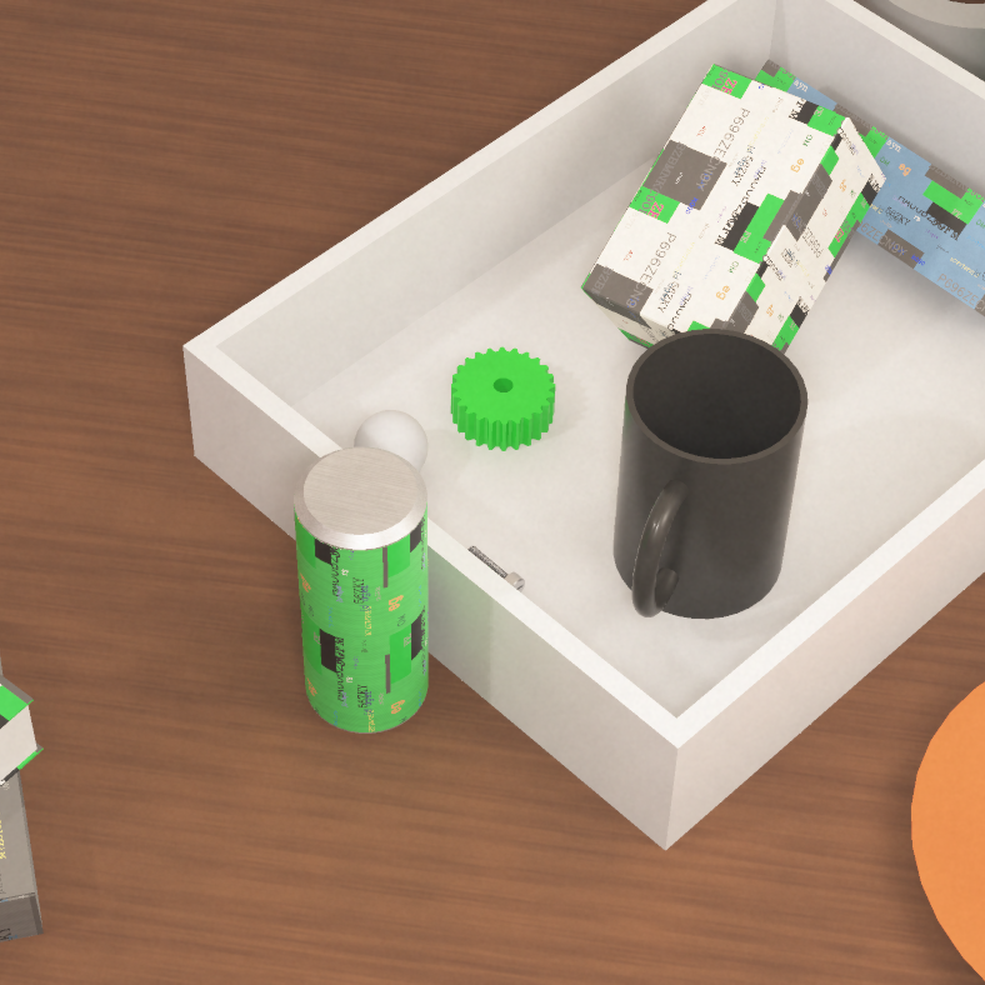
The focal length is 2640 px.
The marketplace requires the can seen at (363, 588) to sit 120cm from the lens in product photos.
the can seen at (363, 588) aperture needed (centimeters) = 5
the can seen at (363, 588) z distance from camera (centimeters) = 105
